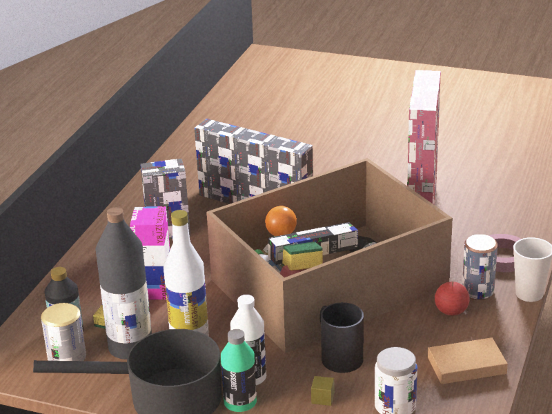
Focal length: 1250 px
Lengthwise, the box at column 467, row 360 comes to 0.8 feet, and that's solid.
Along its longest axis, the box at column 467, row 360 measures 0.8 feet.
